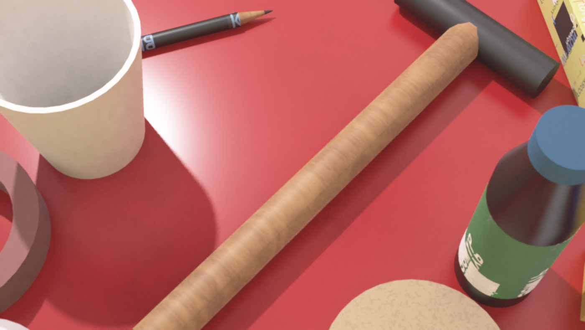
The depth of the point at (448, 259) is 449 millimetres.
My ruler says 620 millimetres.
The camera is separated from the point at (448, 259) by 620 millimetres.
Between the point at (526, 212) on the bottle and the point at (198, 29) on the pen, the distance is 357 millimetres.
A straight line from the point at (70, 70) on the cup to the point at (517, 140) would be 376 millimetres long.
